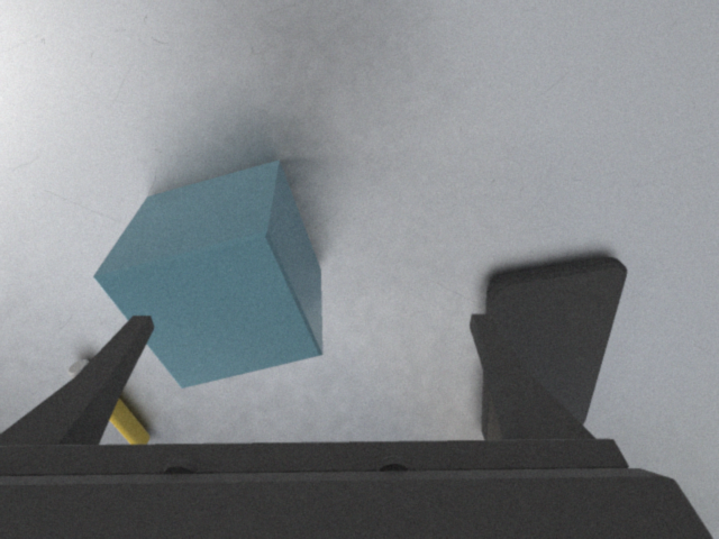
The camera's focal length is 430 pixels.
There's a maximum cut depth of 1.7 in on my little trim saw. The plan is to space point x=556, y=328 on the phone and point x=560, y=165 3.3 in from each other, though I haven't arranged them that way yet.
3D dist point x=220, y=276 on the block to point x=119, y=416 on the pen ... 6.6 in
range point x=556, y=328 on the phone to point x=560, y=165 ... 3.7 in
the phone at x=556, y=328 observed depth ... 9.4 in
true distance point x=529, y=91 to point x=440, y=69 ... 1.5 in
